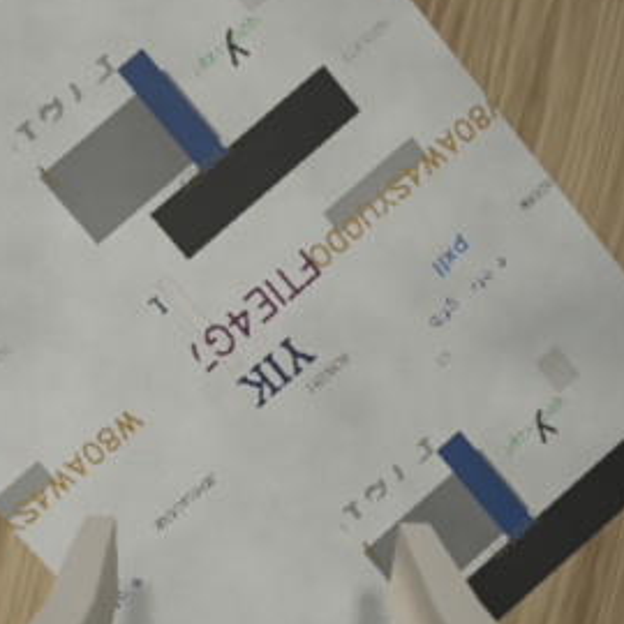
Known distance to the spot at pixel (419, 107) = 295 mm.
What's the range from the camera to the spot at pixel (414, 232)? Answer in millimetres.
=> 290 mm
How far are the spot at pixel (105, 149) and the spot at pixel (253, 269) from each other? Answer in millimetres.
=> 74 mm
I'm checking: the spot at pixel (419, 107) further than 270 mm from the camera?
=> yes
